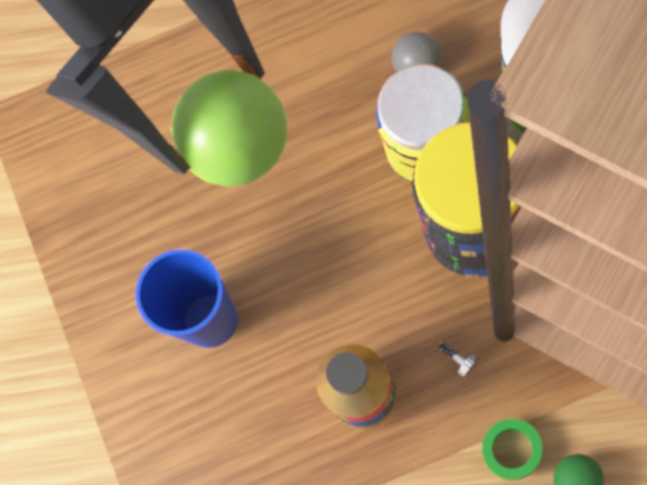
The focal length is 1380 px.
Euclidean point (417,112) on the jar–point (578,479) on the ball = 0.309m
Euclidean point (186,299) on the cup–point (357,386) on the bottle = 0.204m
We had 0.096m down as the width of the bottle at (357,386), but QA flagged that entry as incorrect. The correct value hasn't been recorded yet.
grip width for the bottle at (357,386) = 0.053m
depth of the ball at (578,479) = 1.065m
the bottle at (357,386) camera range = 1.015m
